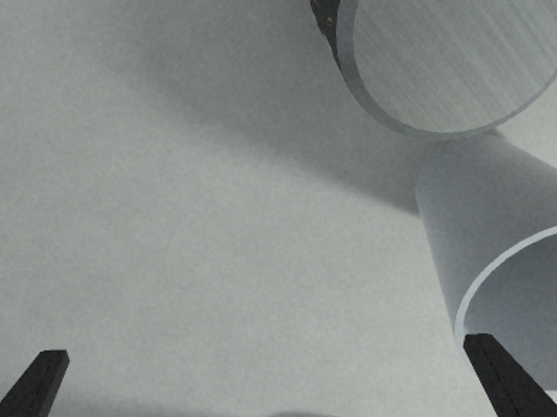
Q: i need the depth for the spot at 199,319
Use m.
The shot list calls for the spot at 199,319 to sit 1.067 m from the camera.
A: approximately 0.339 m
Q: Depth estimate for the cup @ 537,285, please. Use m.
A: approximately 0.254 m
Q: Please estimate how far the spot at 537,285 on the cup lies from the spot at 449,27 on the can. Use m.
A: approximately 0.17 m
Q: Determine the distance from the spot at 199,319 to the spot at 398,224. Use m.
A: approximately 0.148 m
